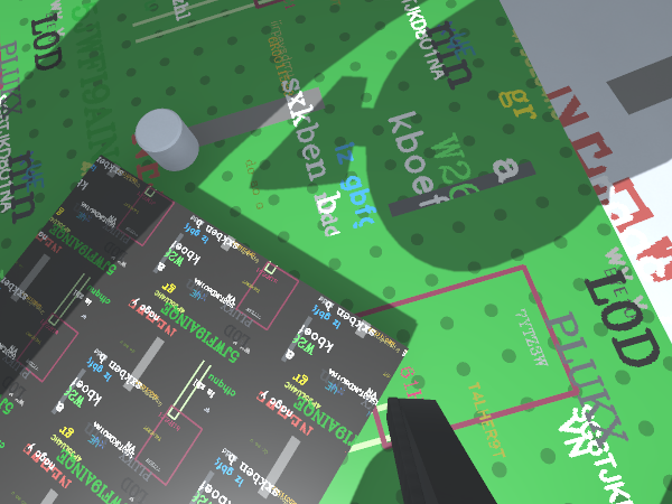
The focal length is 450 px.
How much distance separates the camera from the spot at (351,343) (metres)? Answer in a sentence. The depth of the spot at (351,343) is 0.166 metres.
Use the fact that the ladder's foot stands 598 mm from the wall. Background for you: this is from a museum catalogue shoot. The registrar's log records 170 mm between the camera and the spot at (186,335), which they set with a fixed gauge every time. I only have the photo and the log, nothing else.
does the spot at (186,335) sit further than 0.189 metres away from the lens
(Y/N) N
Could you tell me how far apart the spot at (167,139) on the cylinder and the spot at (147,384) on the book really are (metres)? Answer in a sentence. The direct distance between the spot at (167,139) on the cylinder and the spot at (147,384) on the book works out to 0.098 metres.
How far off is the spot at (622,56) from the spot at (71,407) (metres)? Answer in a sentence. From the spot at (71,407) to the spot at (622,56) it is 0.269 metres.
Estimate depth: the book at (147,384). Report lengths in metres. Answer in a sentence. The book at (147,384) has a depth from the camera of 0.167 metres.
